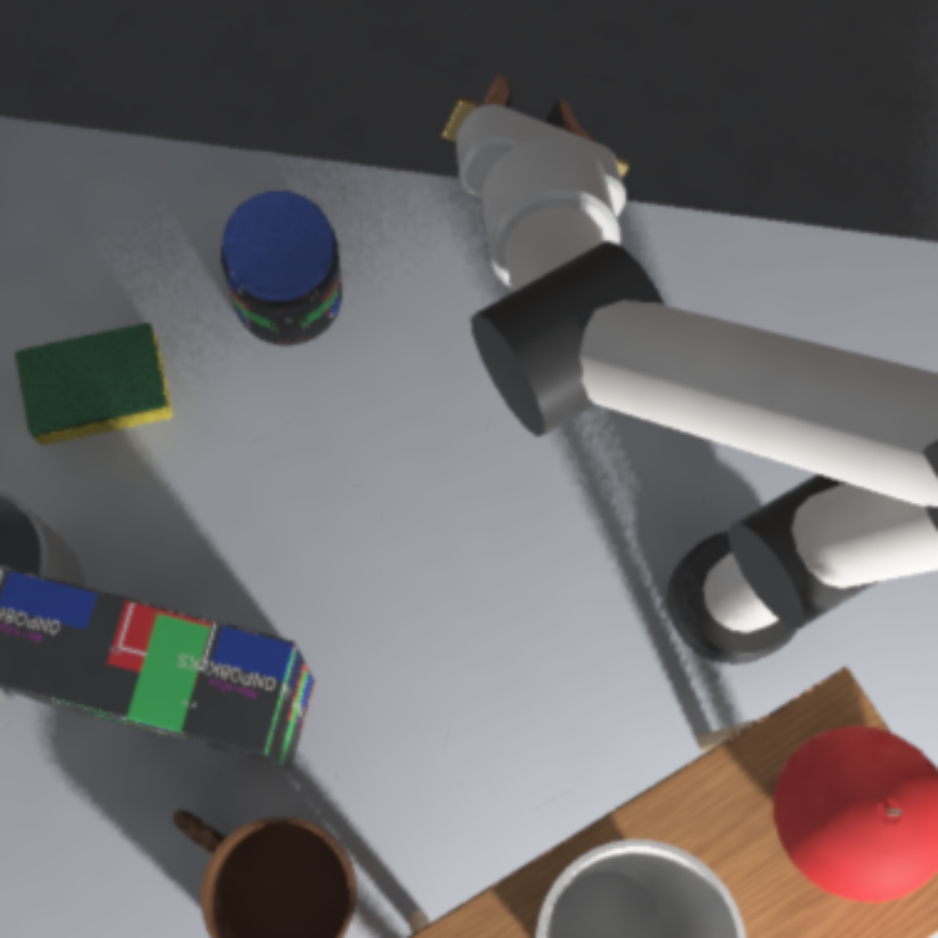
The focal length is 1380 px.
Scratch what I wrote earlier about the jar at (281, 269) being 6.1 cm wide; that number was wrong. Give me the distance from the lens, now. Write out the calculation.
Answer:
Actual size ≈ 7.2 cm
Endpoints: (224, 268), (338, 268)
Size in the image = 338 − 224 = 114 px
Distance = focal length × actual size ÷ size in the image = 1380 × 7.2 ÷ 114 = 87.2 cm
